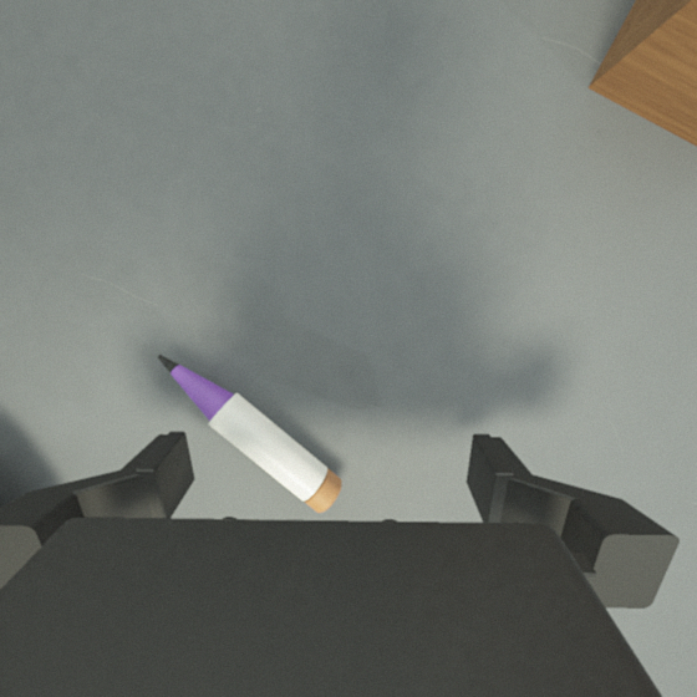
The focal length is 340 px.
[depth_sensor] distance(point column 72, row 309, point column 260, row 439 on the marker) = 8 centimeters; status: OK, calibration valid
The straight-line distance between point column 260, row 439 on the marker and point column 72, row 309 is 8 centimeters.
